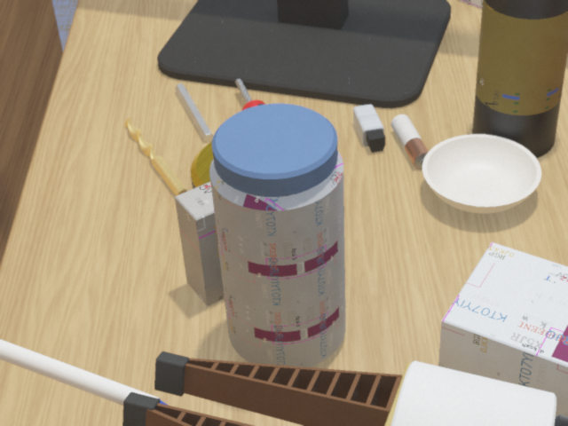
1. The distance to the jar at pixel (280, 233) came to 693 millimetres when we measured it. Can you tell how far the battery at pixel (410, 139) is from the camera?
970 millimetres
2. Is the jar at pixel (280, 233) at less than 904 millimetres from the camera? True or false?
true
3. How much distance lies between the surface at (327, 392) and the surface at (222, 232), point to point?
149 millimetres
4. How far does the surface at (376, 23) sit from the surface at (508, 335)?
525 millimetres
